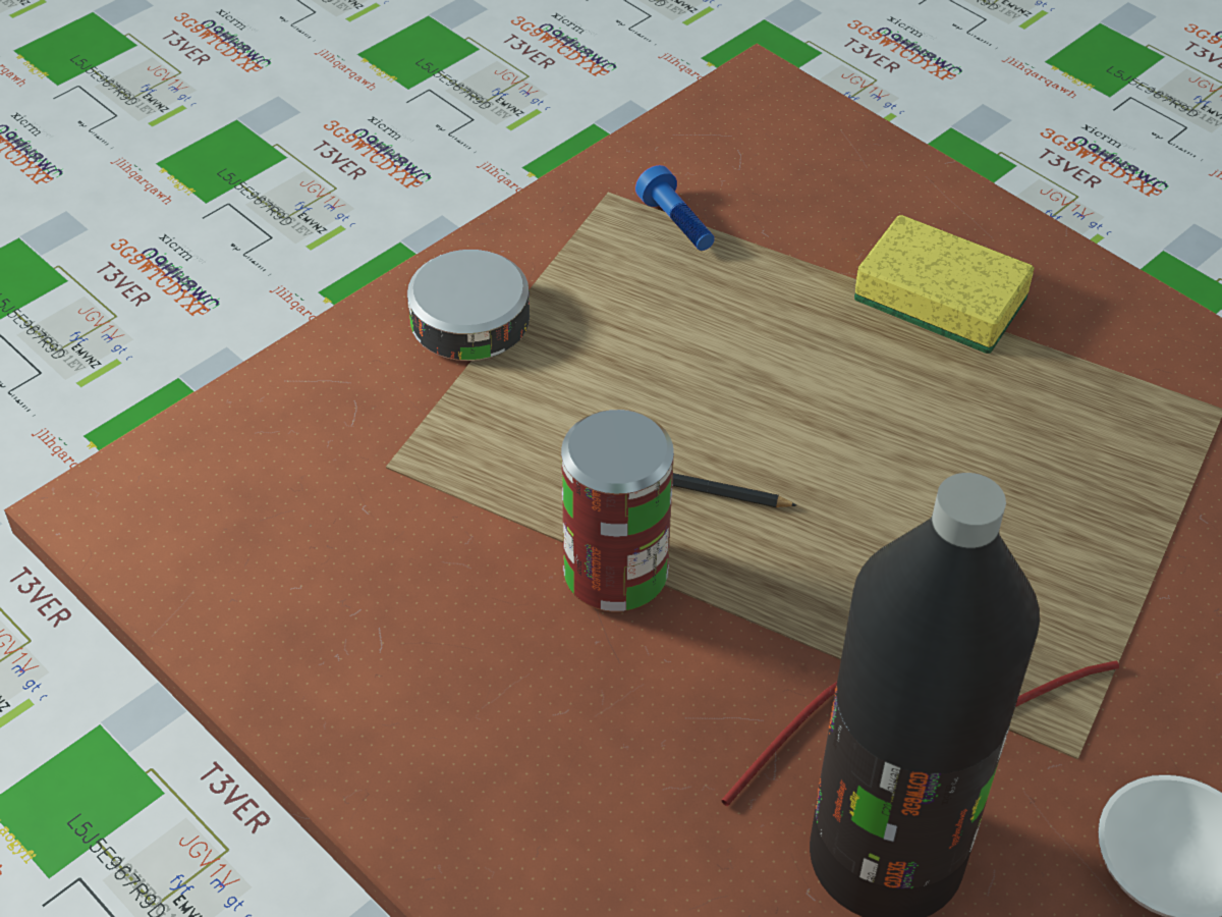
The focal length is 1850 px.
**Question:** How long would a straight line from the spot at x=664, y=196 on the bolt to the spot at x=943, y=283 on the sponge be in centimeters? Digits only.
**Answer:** 22

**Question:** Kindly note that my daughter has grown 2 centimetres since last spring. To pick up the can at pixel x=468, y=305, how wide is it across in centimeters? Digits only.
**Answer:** 8

